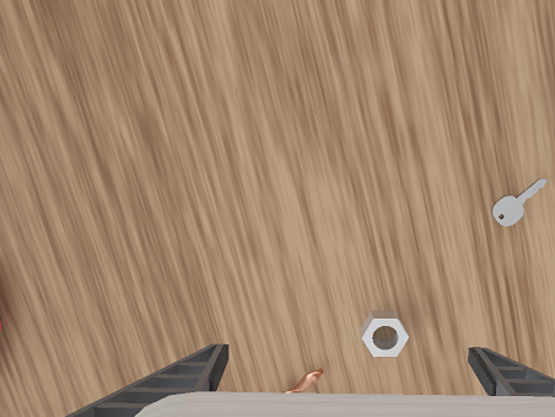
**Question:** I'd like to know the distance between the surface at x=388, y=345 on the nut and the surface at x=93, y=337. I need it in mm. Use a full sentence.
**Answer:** A string stretched from the surface at x=388, y=345 on the nut to the surface at x=93, y=337 would measure 244 mm.

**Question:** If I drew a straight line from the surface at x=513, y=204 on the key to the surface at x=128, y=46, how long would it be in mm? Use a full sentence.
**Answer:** Taking depth into account, the surface at x=513, y=204 on the key and the surface at x=128, y=46 are 313 mm apart.

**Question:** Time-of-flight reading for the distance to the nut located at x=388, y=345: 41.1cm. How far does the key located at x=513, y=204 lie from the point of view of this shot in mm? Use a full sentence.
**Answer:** The camera sees the key located at x=513, y=204 at a depth of 387 mm.

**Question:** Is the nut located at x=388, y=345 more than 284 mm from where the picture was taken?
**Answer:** yep

